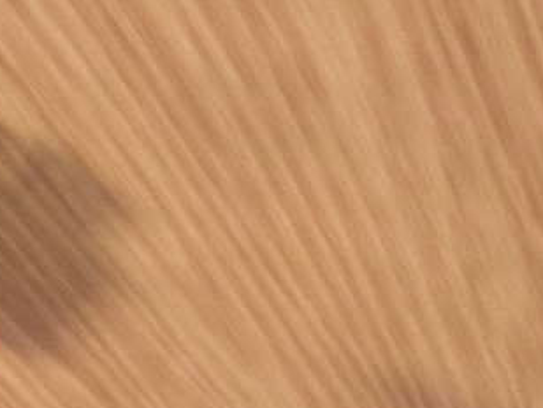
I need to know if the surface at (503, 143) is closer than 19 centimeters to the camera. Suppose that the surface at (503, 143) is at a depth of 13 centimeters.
yes

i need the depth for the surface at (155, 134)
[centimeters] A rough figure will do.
The distance from the camera to the surface at (155, 134) is 13 centimeters.

